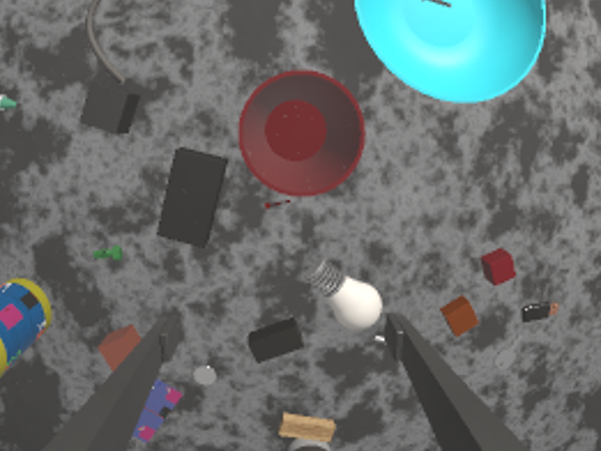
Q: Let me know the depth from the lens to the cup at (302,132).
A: 37.9cm.
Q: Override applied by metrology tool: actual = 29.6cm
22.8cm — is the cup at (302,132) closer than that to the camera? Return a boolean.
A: False
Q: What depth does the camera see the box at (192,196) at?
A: 28.2cm.
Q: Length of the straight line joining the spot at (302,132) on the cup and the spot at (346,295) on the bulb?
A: 11cm.
